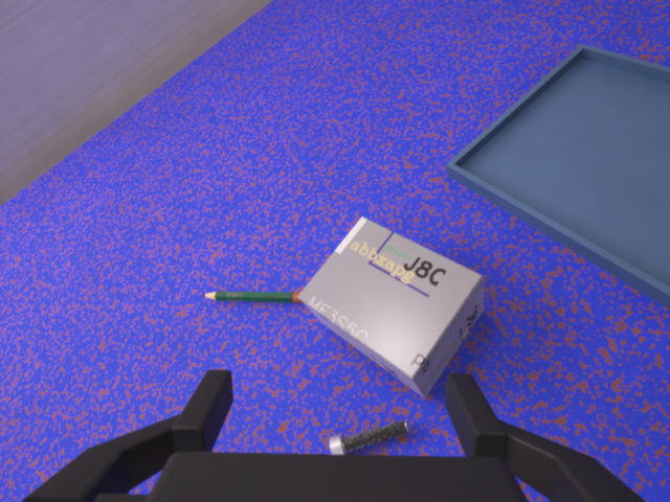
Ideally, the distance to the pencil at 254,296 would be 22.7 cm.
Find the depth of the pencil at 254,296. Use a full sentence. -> The pencil at 254,296 sits 29.1 cm from the camera.
